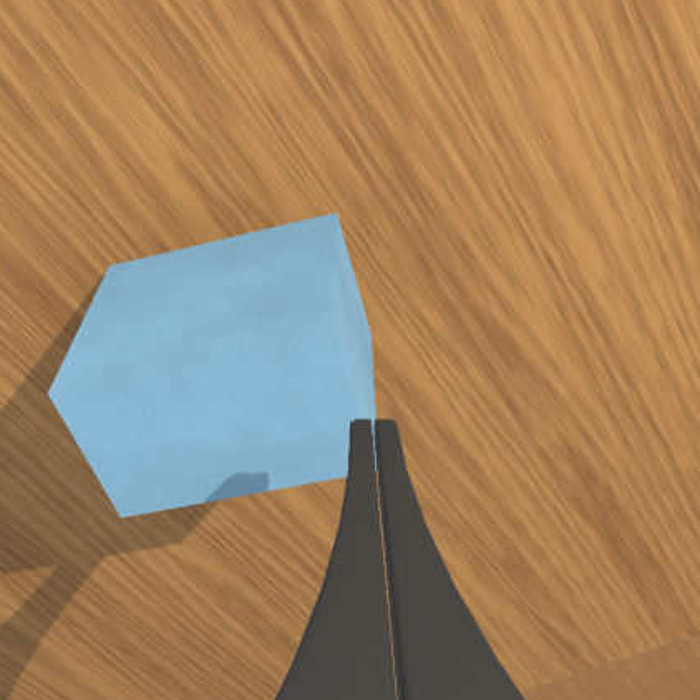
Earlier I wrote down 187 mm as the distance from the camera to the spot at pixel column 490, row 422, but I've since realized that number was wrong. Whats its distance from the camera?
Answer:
Roughly 258 mm.
